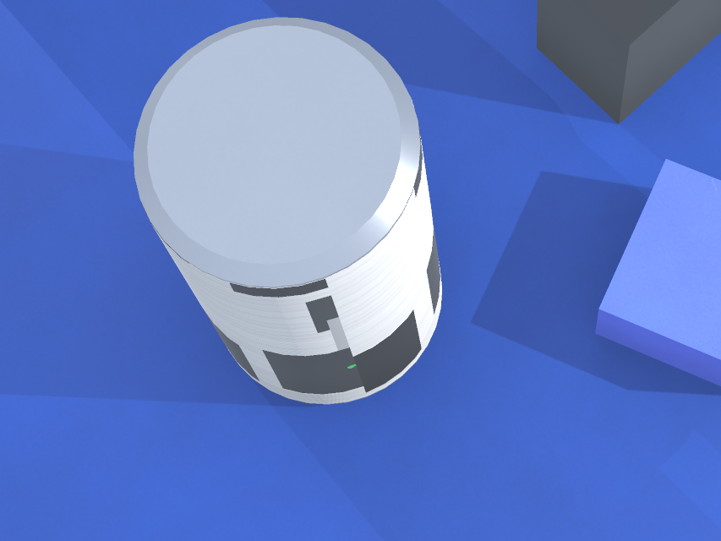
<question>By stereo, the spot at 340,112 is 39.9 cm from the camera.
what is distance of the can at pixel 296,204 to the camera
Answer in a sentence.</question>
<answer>The camera sees the can at pixel 296,204 at a depth of 39.3 cm.</answer>
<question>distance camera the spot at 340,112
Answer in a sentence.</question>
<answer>The range from the camera to the spot at 340,112 is 39.9 cm.</answer>
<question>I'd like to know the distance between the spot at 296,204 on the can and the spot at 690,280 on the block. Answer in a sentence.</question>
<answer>A string stretched from the spot at 296,204 on the can to the spot at 690,280 on the block would measure 13.7 cm.</answer>
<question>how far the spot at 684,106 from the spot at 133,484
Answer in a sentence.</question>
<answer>Measured point to point, the spot at 684,106 and the spot at 133,484 are 19.5 cm apart.</answer>
